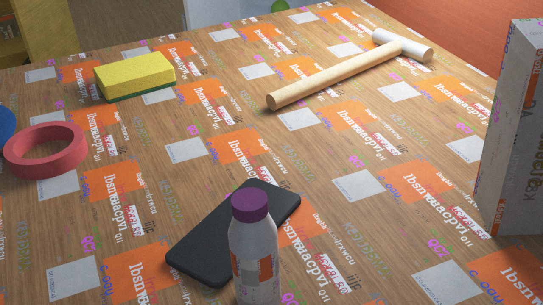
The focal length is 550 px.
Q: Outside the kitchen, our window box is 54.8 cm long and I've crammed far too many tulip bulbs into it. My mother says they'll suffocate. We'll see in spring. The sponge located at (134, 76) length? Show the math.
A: Distance ≈ 82.7 cm
Edges: (98, 86), (172, 66)
Span in the image = √((172 − 98)² + (86 − 66)²) = 77 px
Physical span = distance × span in the image ÷ focal length = 82.7 × 77 ÷ 550 = 11.6 cm
